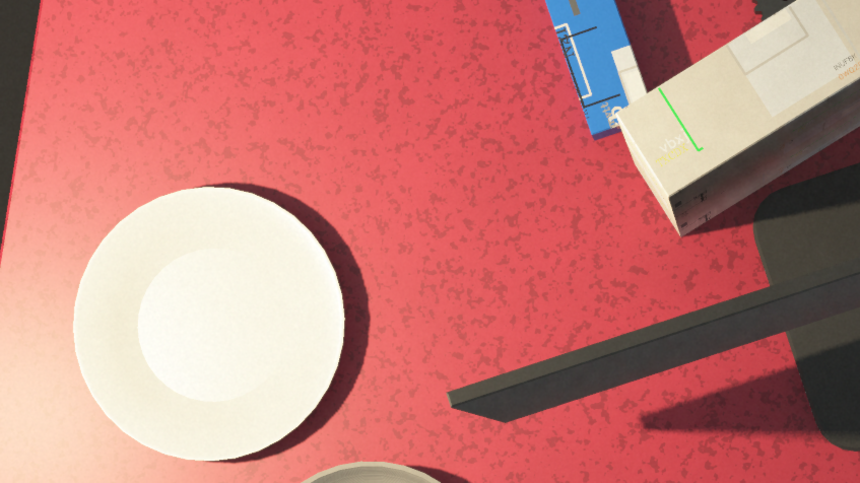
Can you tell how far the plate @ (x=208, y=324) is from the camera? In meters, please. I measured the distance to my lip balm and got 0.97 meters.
~2.12 meters
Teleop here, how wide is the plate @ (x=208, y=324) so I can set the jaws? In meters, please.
~0.17 meters
